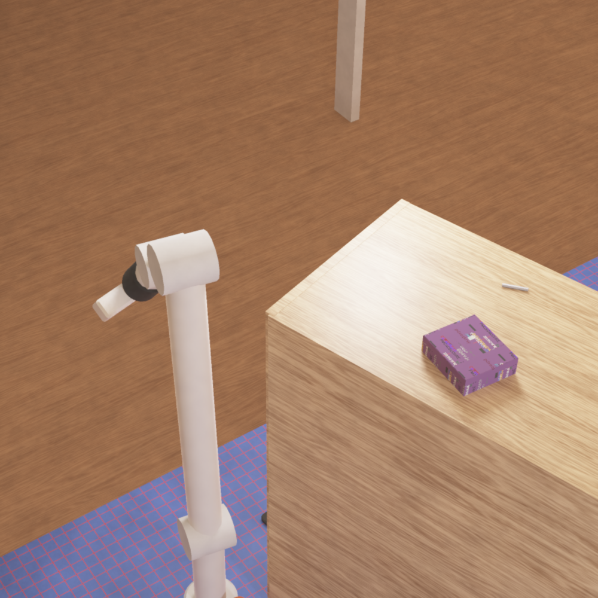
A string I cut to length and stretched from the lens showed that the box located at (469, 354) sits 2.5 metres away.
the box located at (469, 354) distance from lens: 2.5 metres
